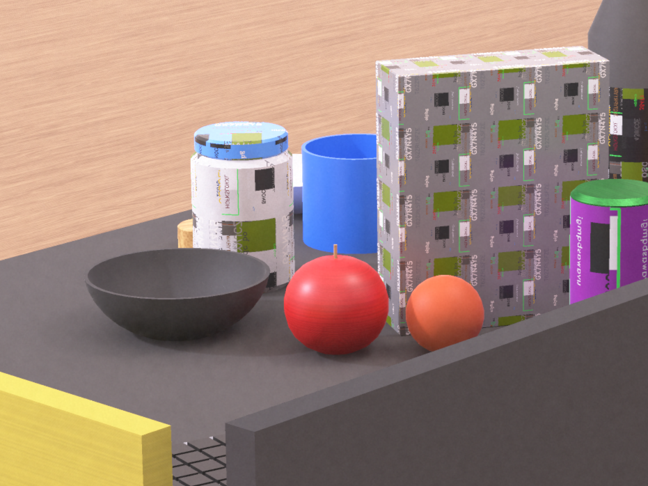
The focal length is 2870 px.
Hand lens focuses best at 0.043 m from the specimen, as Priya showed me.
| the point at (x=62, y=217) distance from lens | 5.1 m. |
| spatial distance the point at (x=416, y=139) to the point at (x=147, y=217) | 3 m. |
